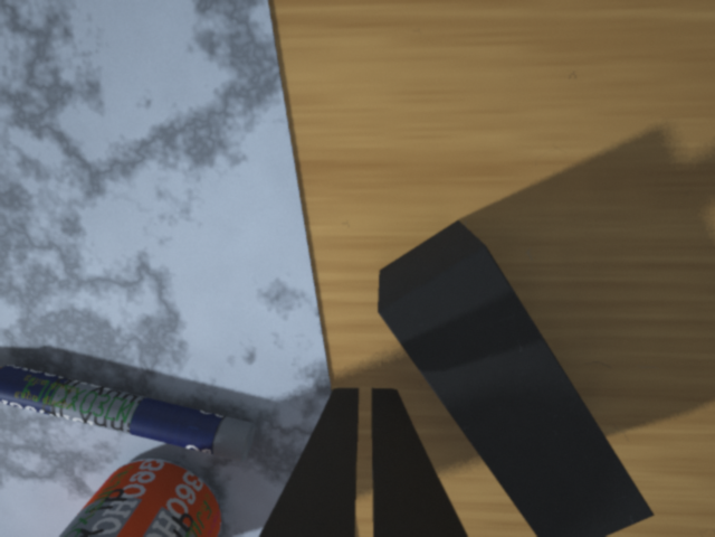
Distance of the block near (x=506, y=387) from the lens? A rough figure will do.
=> 0.12 metres.
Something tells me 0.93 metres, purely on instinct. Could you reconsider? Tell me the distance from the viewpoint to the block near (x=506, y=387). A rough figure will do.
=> 0.12 metres.
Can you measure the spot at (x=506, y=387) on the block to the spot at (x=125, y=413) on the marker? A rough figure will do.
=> 0.14 metres.
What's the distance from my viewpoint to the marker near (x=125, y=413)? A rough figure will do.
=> 0.16 metres.
